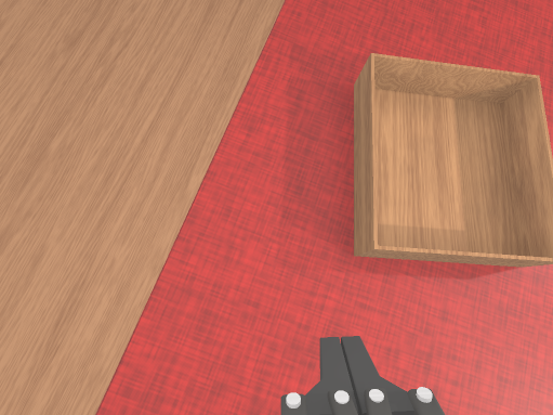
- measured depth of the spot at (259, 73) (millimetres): 411
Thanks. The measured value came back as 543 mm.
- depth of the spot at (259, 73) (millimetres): 543
